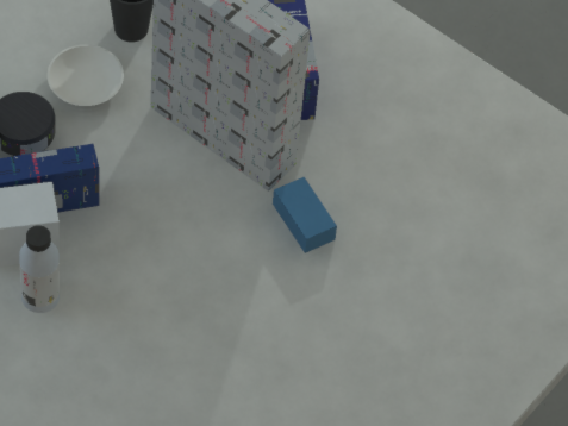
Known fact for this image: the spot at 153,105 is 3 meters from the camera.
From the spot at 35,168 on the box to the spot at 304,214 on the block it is 0.3 meters.
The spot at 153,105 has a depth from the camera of 3 meters.
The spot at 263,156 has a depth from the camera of 2.91 meters.
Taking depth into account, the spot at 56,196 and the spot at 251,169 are 0.22 meters apart.
